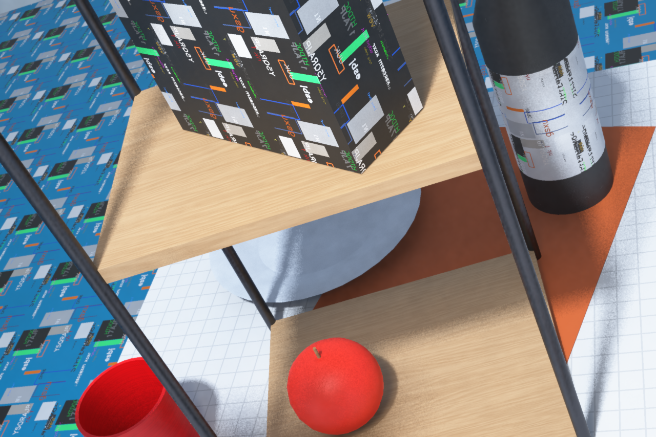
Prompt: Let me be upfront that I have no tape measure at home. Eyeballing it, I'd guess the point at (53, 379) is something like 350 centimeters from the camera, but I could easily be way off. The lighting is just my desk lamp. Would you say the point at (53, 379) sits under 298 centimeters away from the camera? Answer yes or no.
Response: Yes.

